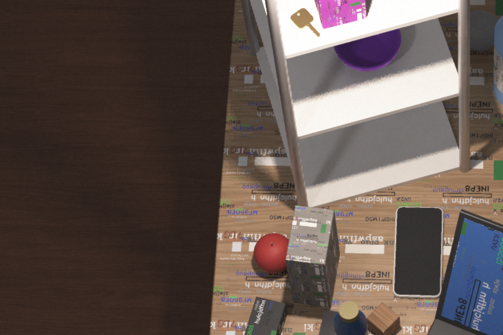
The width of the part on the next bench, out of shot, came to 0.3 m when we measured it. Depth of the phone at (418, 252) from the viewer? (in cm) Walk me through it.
True span ≈ 7.5 cm
Edge pixels: (394, 251), (442, 253)
Span in the image = √((442 - 394)² + (253 - 251)²) = 48 px
Focal length ≈ 2120 px
Depth = focal length × true span / span in the image = 2120 × 7.5 / 48 = 331.2 cm
